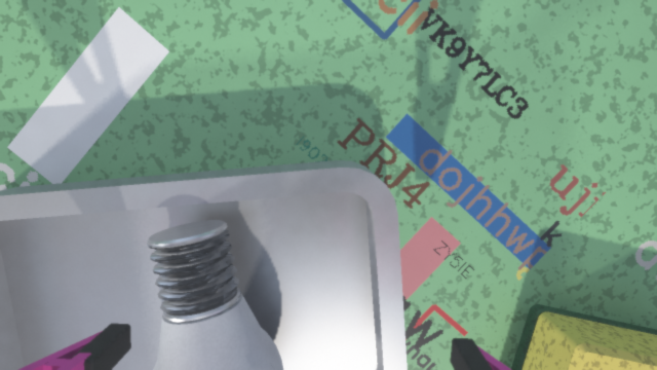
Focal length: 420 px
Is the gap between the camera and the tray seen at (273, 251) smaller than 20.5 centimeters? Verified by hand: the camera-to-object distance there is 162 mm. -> Yes
